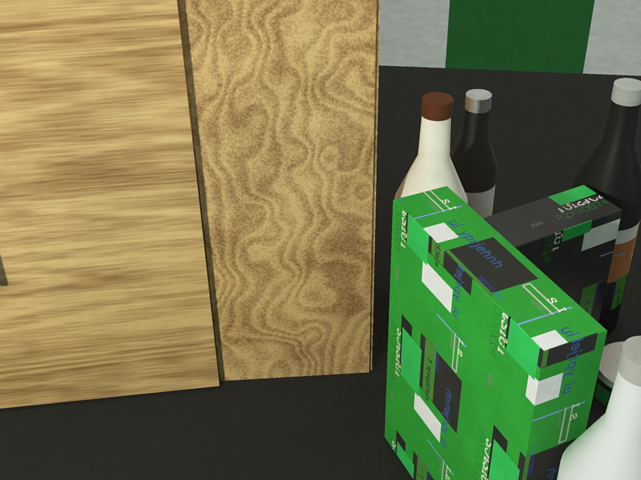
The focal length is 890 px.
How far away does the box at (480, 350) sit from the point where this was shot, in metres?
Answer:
approximately 0.664 meters
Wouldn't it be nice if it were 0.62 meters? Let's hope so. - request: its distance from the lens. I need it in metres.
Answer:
approximately 0.664 meters
